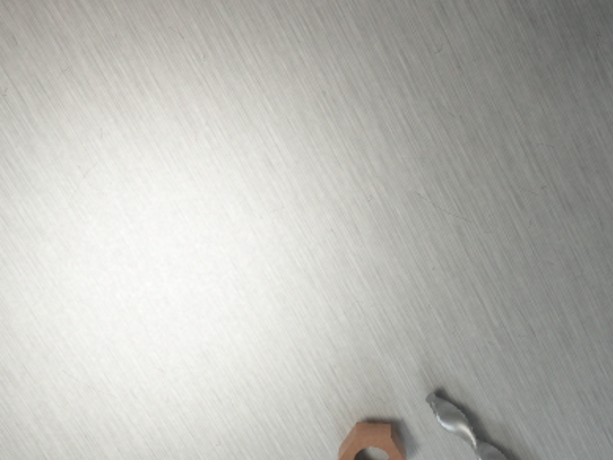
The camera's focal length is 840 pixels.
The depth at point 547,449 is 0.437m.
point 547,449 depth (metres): 0.437
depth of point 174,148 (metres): 0.42
